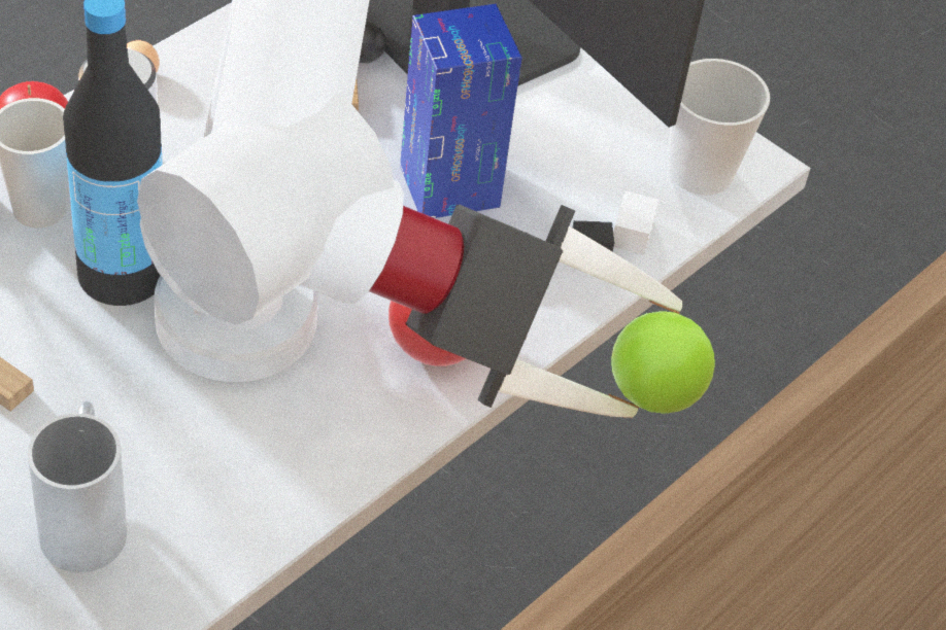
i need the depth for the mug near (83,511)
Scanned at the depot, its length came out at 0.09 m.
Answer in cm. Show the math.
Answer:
Physical size ≈ 9.0 cm (from the question)
Opposite edges: (69, 414), (89, 570)
Size in pixels = √((89 - 69)² + (570 - 414)²) = 157 px
Focal length ≈ 1880 px
Depth = focal length · physical size / size in pixels = 1880 · 9.0 / 157 = 107.8 cm
